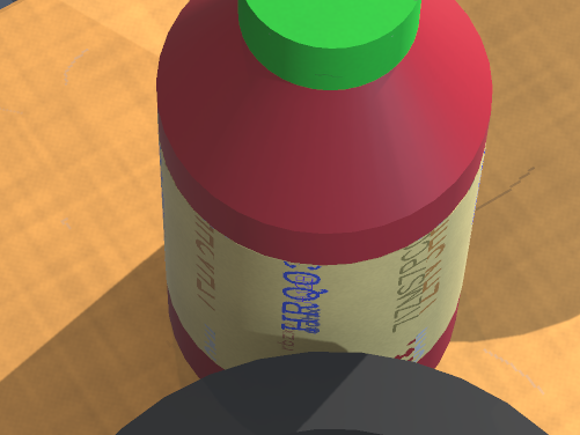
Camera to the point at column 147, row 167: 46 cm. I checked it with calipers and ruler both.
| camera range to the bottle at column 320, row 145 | 36.9 cm |
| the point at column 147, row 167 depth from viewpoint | 46 cm |
